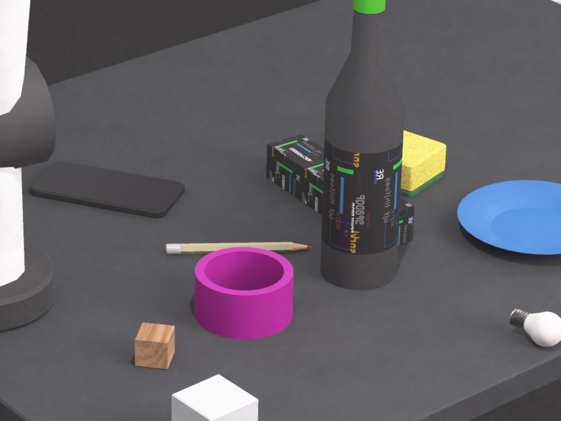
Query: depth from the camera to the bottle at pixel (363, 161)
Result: about 7.6 feet
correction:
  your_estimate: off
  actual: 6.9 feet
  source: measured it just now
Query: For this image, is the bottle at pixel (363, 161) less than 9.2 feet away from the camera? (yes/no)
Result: yes
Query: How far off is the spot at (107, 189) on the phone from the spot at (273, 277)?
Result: about 0.8 feet
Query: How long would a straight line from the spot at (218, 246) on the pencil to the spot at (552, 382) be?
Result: about 3.2 feet
